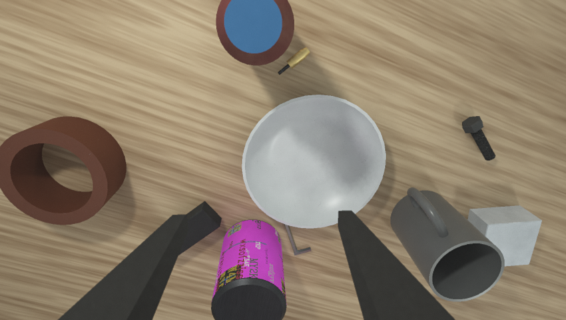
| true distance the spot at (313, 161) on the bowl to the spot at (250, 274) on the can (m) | 0.14 |
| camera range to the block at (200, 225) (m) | 0.37 |
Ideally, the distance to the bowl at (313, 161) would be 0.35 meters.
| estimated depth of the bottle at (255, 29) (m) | 0.17 |
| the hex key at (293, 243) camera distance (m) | 0.41 |
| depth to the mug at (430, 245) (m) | 0.32 |
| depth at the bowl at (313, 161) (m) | 0.37 |
